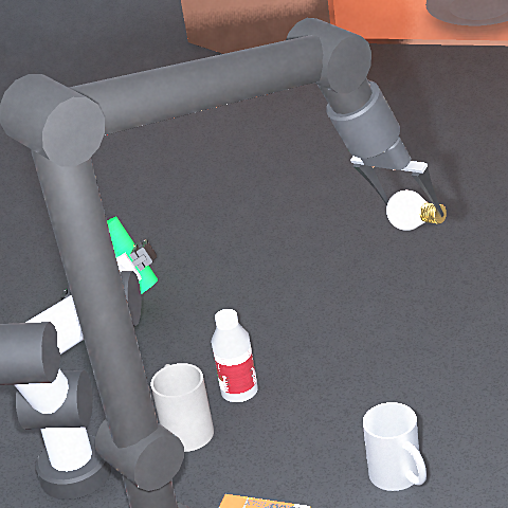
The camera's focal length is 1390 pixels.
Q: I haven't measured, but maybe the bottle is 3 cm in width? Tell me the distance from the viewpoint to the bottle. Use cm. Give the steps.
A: Real span: about 4.8 cm
Edges: (215, 358), (250, 352)
Span in pixels = sqrt((250 - 215)^2 + (358 - 352)^2) = 36 px
Depth = focal length * real span / span in pixels = 1390 * 4.8 / 36 = 185.3 cm
